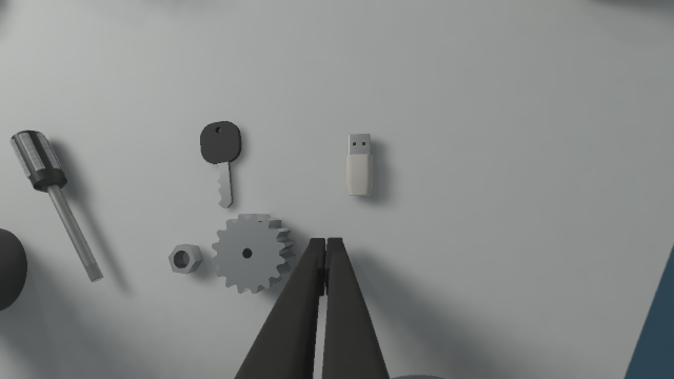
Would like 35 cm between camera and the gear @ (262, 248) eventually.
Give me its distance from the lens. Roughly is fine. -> 16 cm
